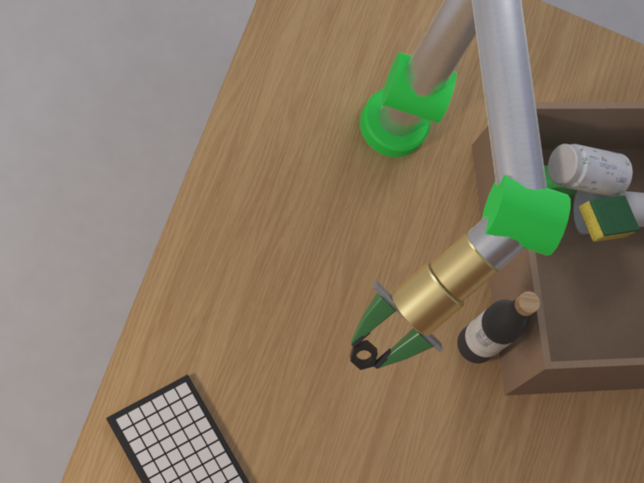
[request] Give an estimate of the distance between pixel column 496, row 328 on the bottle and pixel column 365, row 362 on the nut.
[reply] 0.24 m
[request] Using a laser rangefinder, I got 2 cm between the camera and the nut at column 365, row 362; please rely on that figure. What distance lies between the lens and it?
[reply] I think there's been a mix-up: it looks like 1.97 m, not 2 cm.
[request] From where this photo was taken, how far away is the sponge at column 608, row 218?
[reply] 2.25 m
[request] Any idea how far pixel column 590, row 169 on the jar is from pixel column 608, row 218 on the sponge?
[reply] 0.08 m
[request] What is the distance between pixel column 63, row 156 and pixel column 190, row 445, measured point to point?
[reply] 0.94 m
